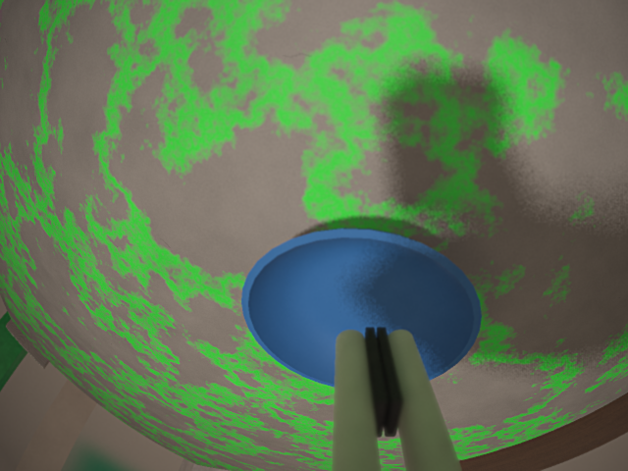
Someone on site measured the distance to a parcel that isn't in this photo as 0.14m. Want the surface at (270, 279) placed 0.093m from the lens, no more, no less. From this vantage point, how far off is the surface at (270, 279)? about 0.115m
